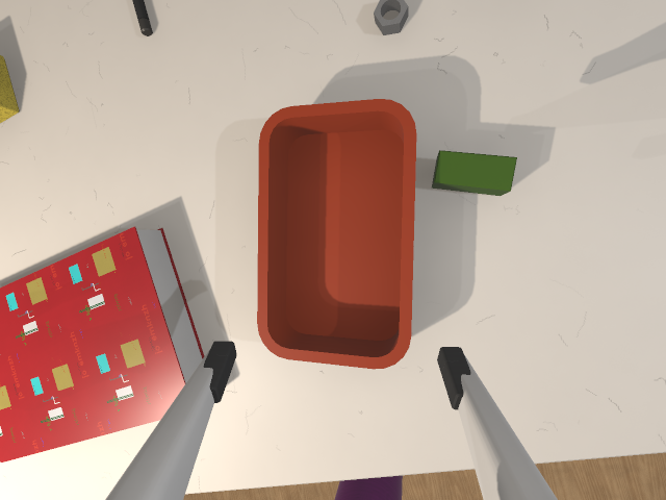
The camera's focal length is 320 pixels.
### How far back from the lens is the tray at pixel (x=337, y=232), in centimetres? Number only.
22.7

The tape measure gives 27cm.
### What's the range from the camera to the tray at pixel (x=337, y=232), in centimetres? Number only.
27

